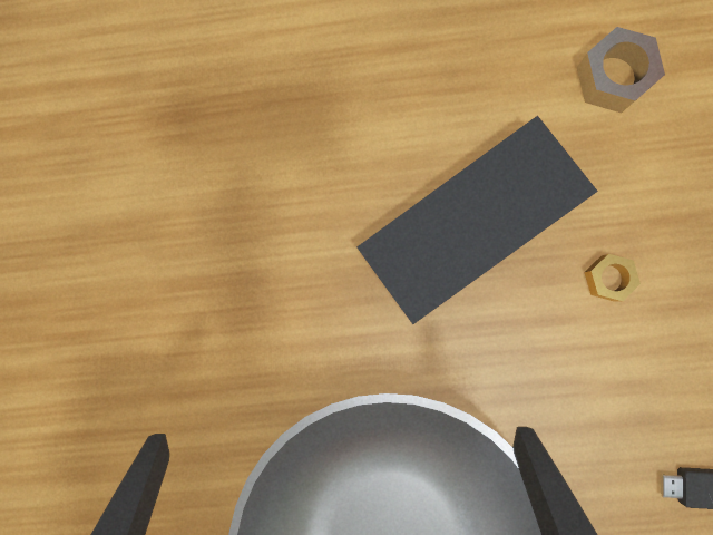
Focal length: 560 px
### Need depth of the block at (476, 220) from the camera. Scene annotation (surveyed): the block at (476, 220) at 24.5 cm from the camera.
24.5 cm

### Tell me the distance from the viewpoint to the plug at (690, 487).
24.4 cm

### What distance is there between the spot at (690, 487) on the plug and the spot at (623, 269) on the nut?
9.9 cm

